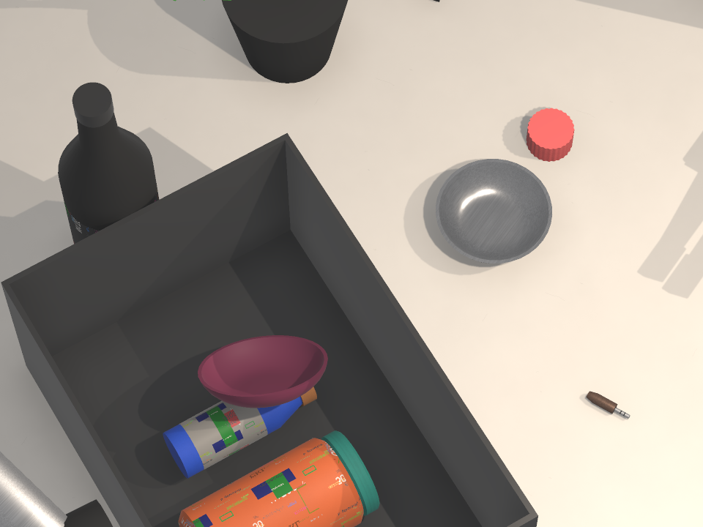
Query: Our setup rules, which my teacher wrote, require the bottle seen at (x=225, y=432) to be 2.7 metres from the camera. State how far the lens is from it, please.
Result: ~2.2 metres
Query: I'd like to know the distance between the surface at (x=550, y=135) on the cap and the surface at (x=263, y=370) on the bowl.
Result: ~0.3 metres
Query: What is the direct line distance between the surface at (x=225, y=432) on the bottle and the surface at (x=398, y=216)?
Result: ~0.3 metres
